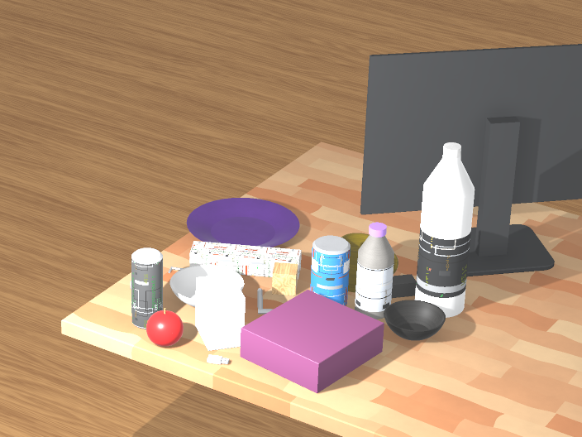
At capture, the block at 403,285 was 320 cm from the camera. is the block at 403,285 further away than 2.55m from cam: Yes.
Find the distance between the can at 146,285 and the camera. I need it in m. 3.04m.
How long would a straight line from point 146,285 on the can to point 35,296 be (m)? 1.48m.
